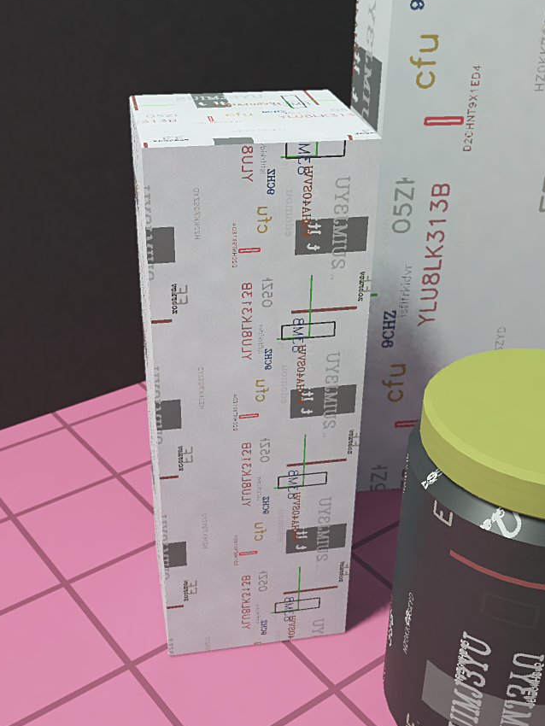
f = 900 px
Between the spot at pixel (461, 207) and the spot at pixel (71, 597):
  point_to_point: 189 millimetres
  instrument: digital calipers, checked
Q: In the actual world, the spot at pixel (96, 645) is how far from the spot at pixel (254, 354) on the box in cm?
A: 11.8cm.
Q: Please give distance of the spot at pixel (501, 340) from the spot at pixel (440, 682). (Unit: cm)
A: 14.4cm.
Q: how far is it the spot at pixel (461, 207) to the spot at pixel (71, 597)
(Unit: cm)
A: 18.9cm.
